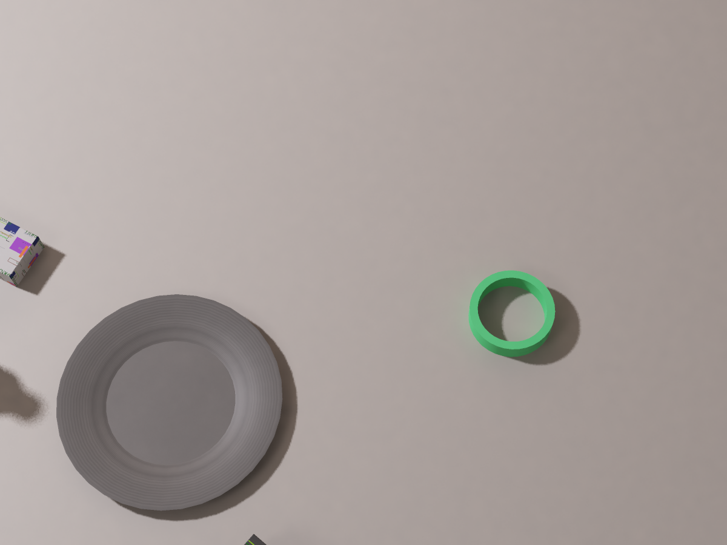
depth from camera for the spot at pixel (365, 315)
147 centimeters.
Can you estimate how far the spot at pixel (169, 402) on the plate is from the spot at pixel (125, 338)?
9 centimeters.
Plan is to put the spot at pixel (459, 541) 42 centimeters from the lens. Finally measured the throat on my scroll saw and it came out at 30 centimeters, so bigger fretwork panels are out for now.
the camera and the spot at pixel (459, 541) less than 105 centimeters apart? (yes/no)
No.
